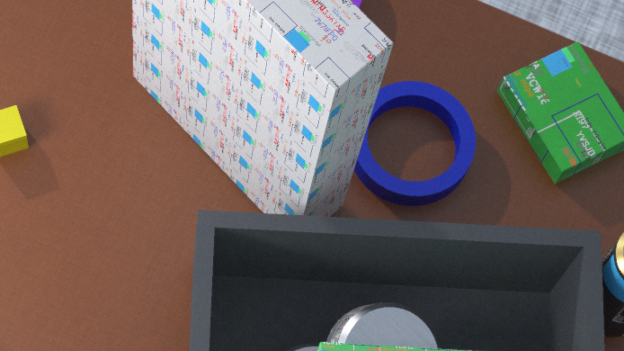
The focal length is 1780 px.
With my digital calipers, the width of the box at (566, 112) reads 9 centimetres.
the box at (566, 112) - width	9 centimetres
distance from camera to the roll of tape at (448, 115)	168 centimetres
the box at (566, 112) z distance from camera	167 centimetres
